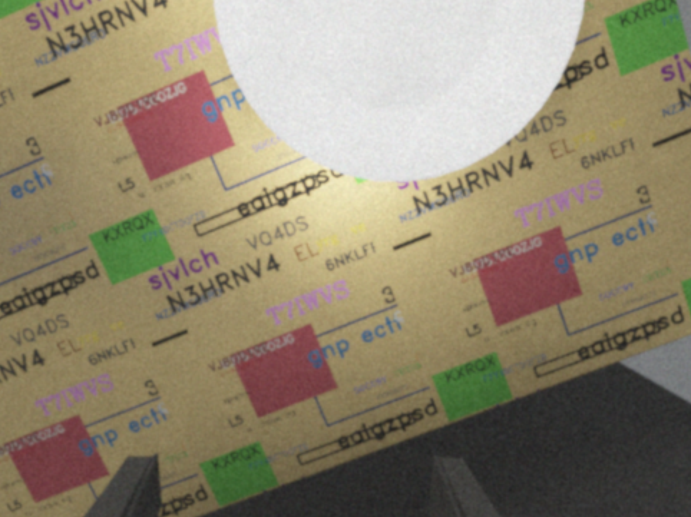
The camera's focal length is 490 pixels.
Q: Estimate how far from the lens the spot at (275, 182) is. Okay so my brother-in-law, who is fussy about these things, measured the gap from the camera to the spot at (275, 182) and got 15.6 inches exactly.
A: That's 15.6 inches.
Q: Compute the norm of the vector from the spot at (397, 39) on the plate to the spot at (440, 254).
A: It comes to 6.8 inches.
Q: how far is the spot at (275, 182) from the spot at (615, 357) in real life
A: Straight line: 12.8 inches.
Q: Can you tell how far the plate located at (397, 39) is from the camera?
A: It's 15 inches away.
